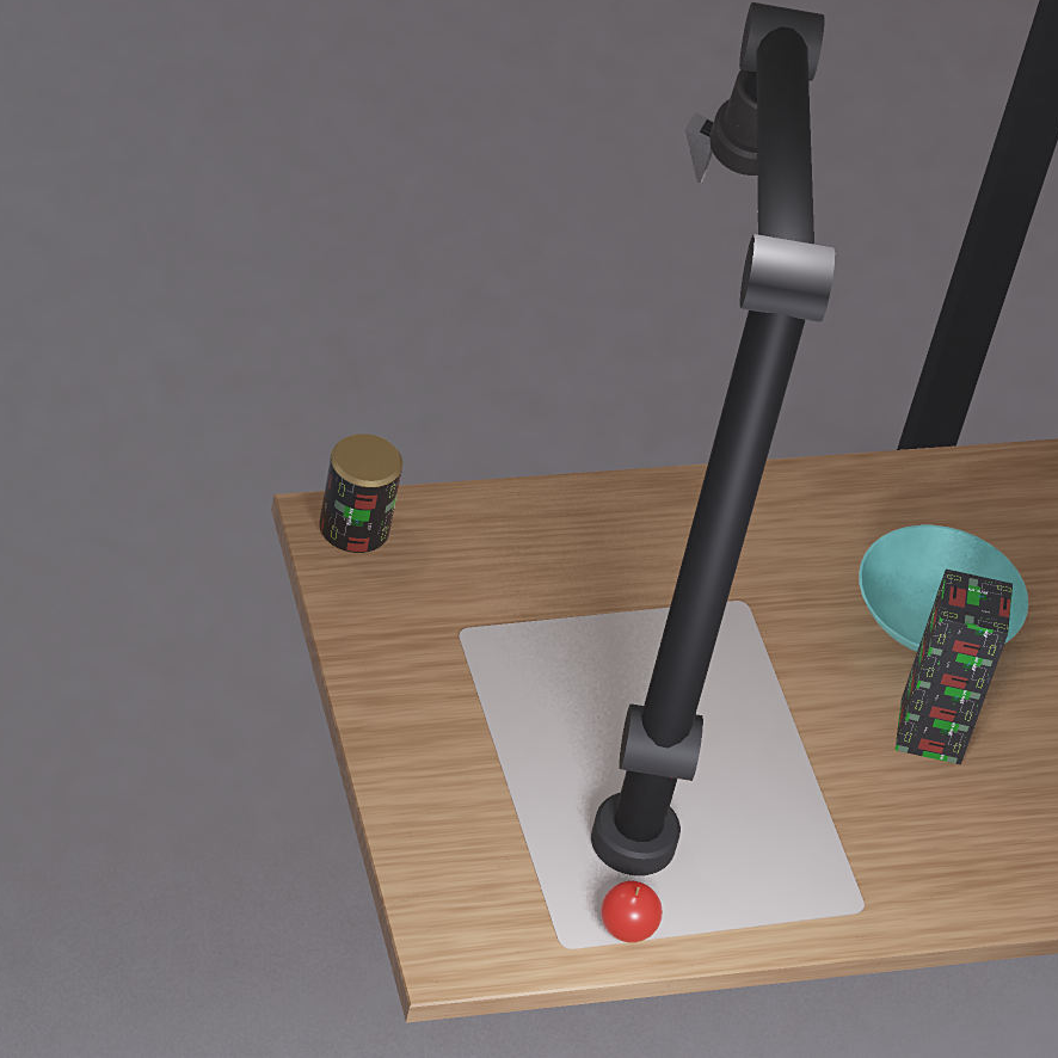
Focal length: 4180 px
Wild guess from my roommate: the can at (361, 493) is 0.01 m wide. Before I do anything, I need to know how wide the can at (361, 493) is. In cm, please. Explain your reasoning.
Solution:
Distance from the camera ~ 426.9 cm
Opposite edges: (326, 486), (395, 500)
Apparent size = sqrt((395 - 326)**2 + (500 - 486)**2) = 70 px
Real size = distance from the camera * apparent size / focal length = 426.9 * 70 / 4180 = 7.1 cm
